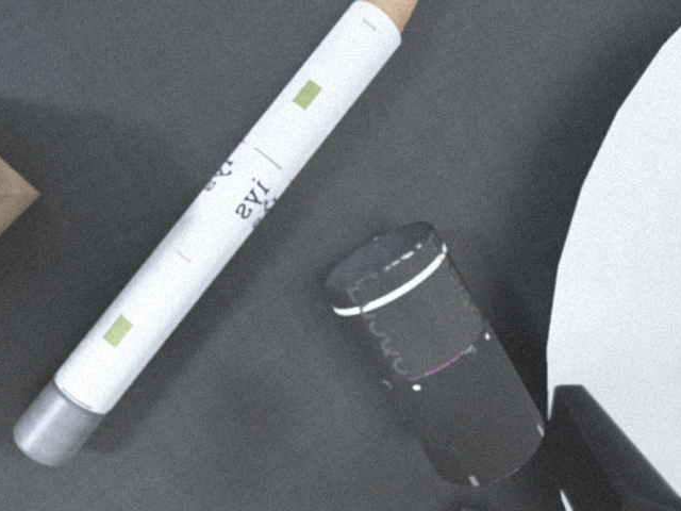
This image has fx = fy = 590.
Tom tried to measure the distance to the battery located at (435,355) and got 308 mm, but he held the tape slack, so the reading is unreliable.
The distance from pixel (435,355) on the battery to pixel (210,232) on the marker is 49 mm.
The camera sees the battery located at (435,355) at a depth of 114 mm.
